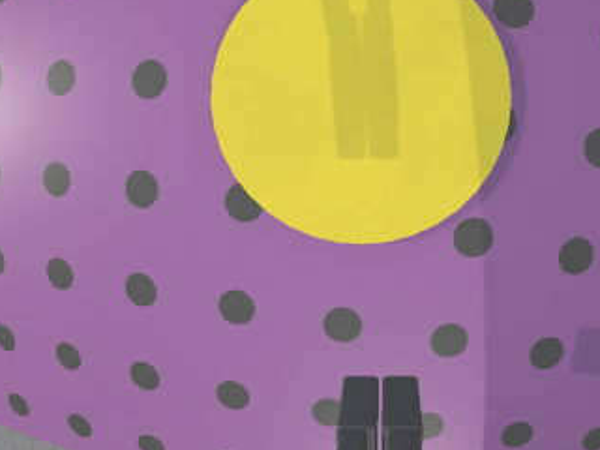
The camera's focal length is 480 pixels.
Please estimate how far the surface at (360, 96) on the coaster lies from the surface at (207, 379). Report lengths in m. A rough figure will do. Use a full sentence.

The straight-line distance between the surface at (360, 96) on the coaster and the surface at (207, 379) is 0.12 meters.

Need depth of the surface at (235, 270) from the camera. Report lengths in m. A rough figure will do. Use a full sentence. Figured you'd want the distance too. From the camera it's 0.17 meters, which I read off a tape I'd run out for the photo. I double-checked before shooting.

In camera coordinates, the surface at (235, 270) has a depth of 0.17 meters.

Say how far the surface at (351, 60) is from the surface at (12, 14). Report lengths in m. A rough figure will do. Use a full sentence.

In the real scene, the surface at (351, 60) and the surface at (12, 14) are separated by 0.14 meters, point to point.

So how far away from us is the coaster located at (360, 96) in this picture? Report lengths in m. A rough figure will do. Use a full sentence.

Relative to the camera, the coaster located at (360, 96) sits at a depth of 0.15 meters.

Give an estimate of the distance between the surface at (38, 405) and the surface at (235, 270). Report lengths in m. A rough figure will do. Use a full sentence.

The surface at (38, 405) and the surface at (235, 270) are 0.13 meters apart.

